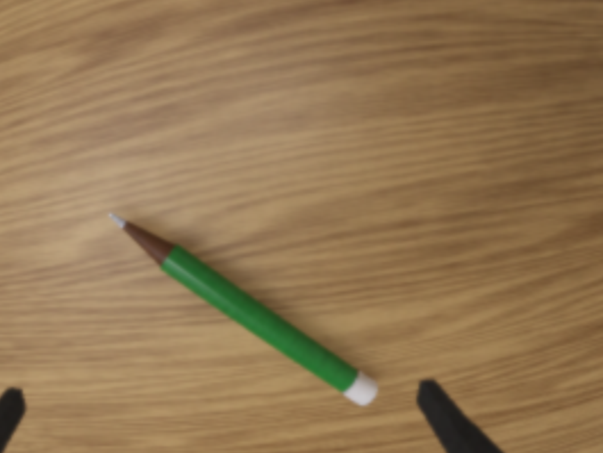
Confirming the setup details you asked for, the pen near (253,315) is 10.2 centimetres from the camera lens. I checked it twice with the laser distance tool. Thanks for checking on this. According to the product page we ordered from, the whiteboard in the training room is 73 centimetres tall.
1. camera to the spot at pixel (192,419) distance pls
Approx. 11.9 centimetres.
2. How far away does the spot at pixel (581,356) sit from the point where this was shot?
Approx. 11.7 centimetres.
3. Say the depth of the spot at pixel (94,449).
Approx. 12.3 centimetres.
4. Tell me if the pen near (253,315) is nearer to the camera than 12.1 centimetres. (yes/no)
Yes.
